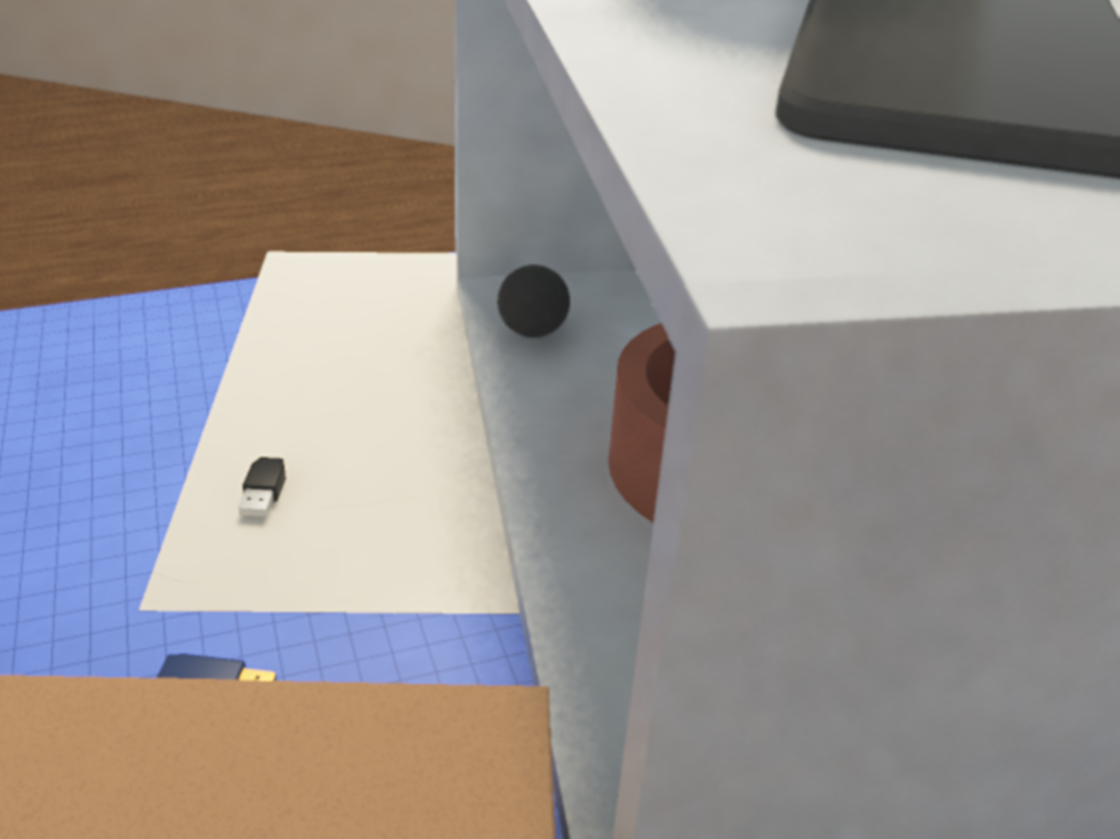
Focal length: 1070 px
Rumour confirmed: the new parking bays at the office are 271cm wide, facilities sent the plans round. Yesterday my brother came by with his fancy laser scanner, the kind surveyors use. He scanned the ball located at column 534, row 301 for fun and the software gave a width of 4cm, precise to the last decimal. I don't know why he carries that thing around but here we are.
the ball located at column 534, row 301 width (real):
4cm
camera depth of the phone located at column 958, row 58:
27cm
